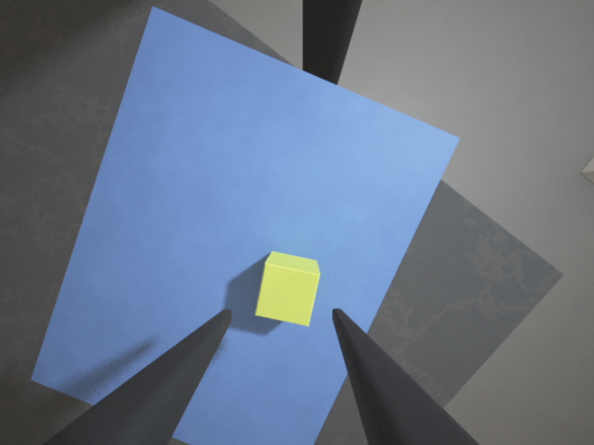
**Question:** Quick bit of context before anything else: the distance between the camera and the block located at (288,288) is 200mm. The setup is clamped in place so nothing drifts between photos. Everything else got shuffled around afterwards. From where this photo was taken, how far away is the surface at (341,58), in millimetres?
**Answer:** 441mm

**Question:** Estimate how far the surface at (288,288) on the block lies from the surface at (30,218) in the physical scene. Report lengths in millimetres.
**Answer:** 301mm

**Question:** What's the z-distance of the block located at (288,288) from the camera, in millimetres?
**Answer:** 200mm

